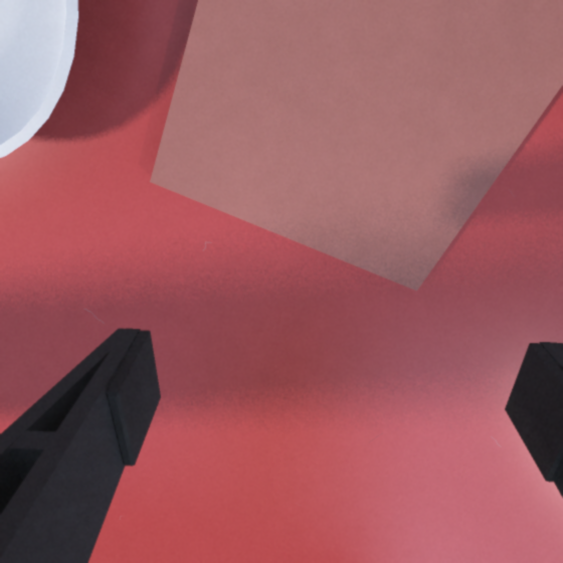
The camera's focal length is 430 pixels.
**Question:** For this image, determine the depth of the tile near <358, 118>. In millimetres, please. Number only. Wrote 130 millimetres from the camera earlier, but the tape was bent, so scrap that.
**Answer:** 137

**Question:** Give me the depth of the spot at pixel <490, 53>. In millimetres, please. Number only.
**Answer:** 126

